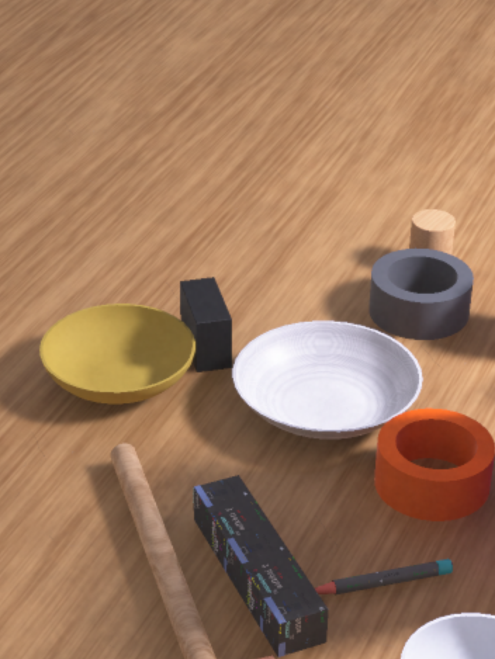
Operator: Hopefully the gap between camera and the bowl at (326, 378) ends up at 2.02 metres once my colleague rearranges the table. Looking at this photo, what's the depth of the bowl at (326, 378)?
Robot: 1.6 metres, roughly.
